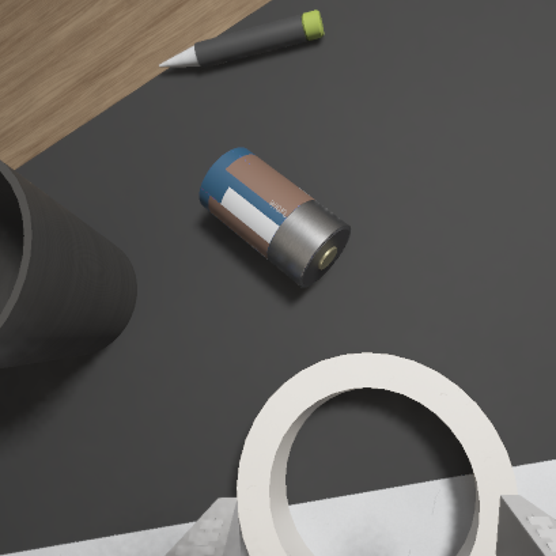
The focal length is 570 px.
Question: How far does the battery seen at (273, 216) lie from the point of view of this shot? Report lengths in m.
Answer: 0.231 metres.

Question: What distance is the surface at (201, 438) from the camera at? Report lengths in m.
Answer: 0.257 metres.

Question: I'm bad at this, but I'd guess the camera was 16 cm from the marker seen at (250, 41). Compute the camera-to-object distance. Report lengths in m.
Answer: 0.273 metres.

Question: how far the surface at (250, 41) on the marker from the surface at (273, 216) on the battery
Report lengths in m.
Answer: 0.101 metres.

